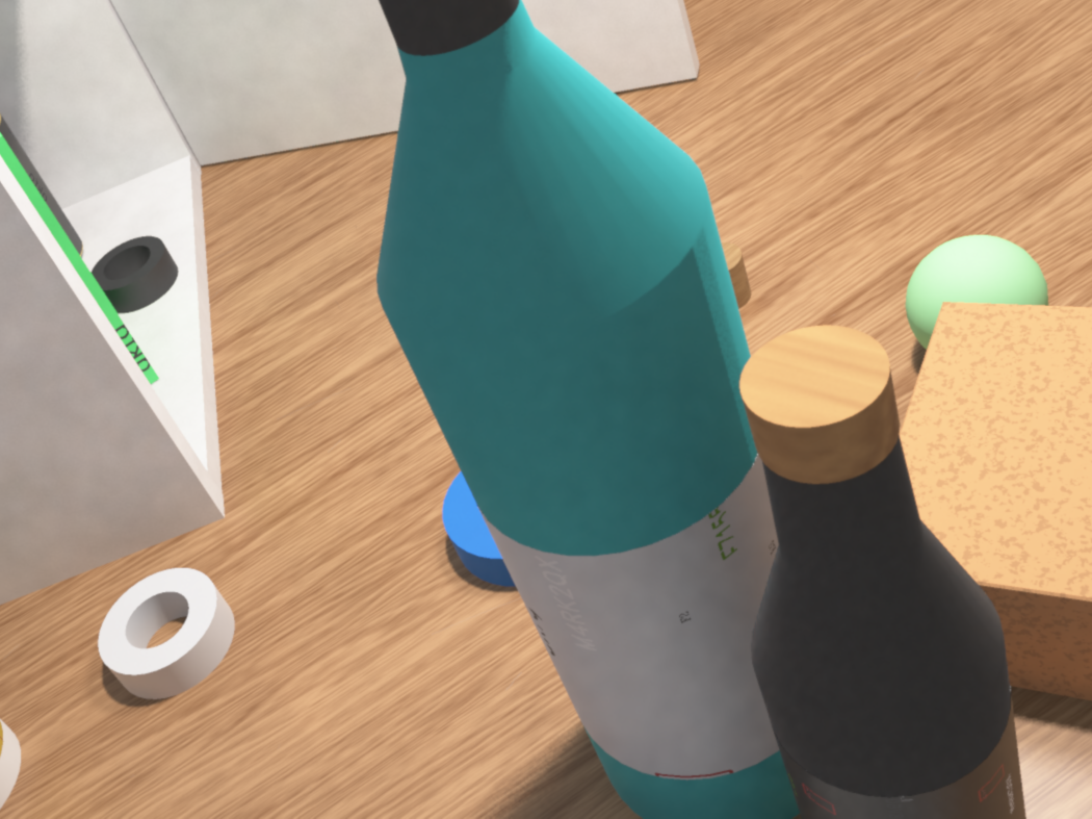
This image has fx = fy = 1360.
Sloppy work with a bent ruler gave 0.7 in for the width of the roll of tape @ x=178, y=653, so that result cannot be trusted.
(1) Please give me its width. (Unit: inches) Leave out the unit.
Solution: 2.3
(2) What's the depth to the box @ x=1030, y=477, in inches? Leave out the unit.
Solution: 17.9
